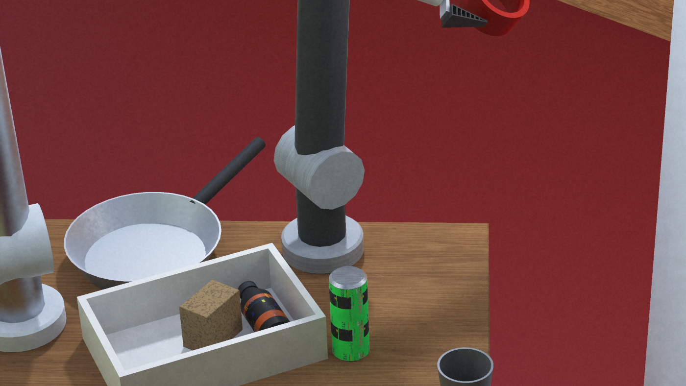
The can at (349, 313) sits 2.4 m from the camera.
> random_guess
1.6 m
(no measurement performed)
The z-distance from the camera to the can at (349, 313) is 2.4 m.
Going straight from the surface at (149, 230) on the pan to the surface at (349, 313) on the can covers 0.47 m.
